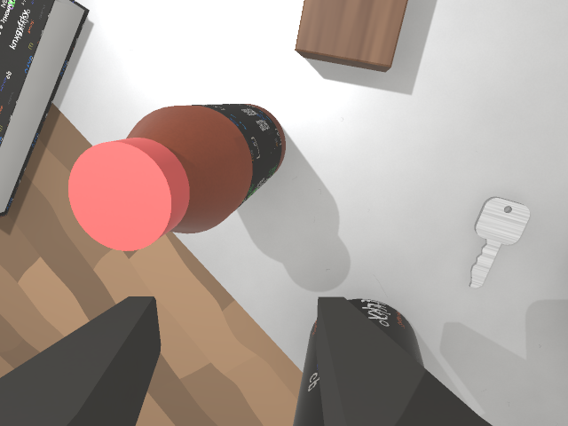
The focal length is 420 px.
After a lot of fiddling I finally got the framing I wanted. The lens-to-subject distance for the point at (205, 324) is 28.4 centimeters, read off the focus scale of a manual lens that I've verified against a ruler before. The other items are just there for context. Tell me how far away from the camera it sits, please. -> 28.4 centimeters
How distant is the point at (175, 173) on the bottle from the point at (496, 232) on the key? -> 18.9 centimeters
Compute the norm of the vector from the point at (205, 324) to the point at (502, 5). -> 24.9 centimeters
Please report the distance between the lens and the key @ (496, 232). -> 23.3 centimeters
